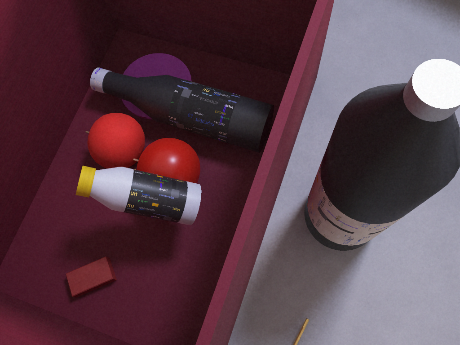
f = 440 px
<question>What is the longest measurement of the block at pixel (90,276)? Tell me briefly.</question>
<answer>Estimated 2.1 inches.</answer>
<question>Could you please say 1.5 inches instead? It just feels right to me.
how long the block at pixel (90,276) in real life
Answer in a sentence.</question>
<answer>It comes to about 2.1 inches.</answer>
